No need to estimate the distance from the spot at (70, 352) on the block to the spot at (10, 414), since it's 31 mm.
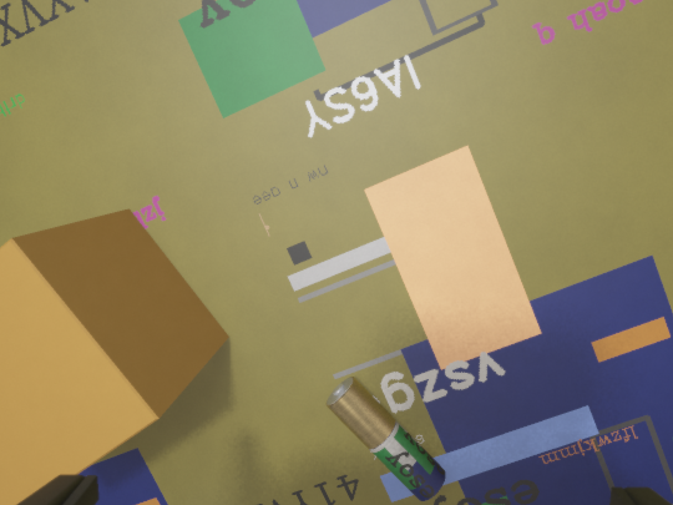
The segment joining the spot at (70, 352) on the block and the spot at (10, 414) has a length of 31 mm.
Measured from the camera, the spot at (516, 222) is 207 mm away.
